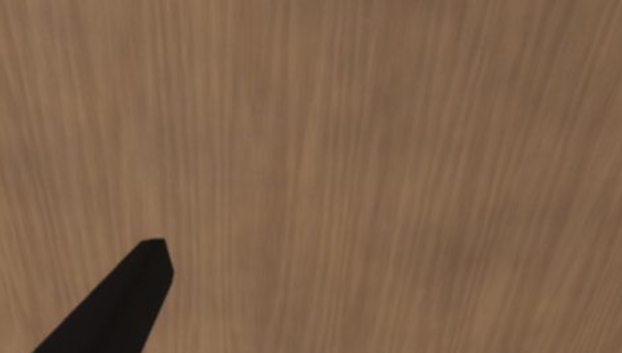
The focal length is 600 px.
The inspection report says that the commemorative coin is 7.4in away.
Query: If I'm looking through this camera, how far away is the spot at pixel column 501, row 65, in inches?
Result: 8.2
